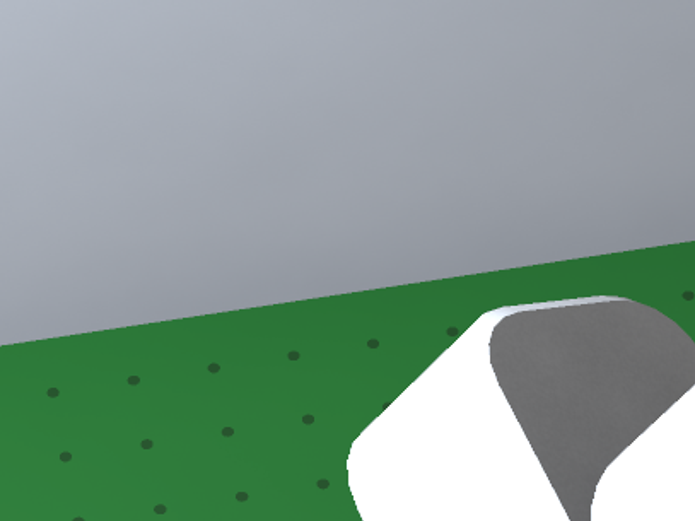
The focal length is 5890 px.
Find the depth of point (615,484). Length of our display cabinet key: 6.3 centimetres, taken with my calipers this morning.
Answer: 97.6 centimetres
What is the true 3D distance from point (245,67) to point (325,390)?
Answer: 10.3 centimetres
